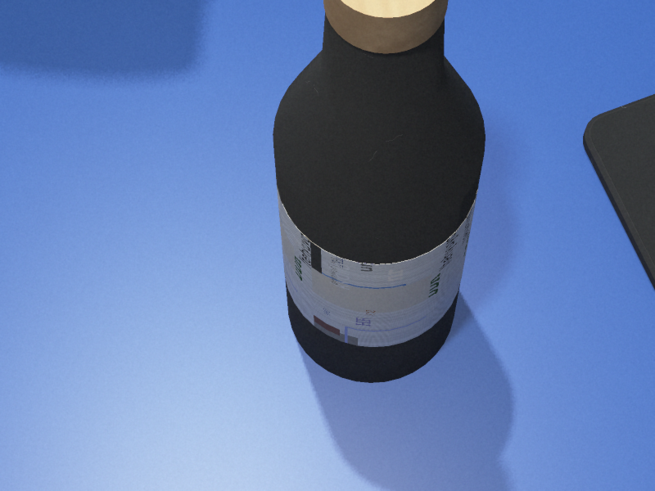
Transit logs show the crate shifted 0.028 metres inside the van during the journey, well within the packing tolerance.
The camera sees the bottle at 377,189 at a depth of 0.449 metres.
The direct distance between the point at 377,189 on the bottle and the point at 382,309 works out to 0.079 metres.
